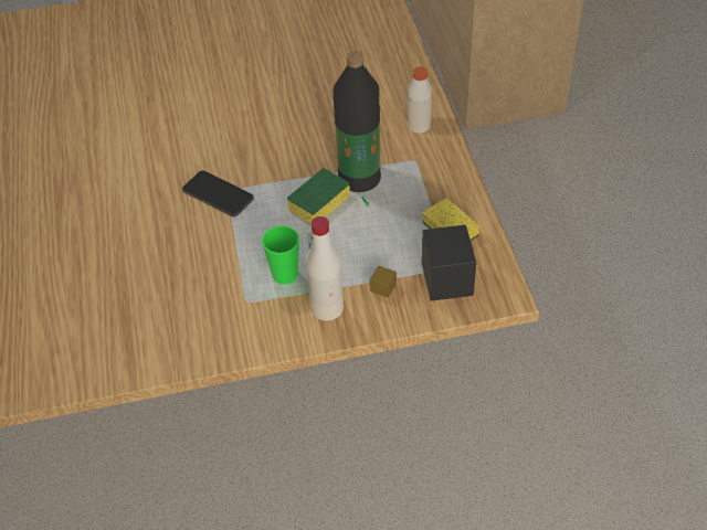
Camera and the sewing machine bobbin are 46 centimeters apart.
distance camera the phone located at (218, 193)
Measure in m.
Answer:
Approx. 2.07 m
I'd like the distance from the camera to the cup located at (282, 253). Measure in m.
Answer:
Approx. 1.83 m
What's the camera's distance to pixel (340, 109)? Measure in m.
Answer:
Approx. 1.91 m
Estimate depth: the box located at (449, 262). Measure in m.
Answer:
Approx. 1.81 m
